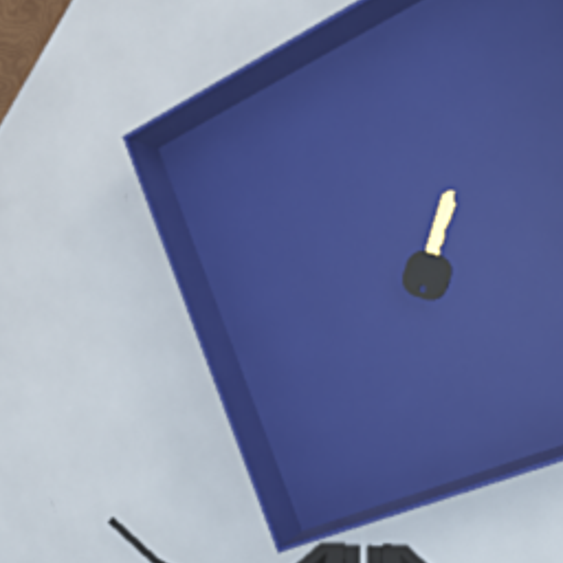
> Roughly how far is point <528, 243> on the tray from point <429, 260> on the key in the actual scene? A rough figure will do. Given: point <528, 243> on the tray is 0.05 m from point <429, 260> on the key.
0.05 m
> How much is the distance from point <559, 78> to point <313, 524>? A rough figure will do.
0.27 m
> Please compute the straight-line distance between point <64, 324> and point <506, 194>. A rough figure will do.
0.28 m
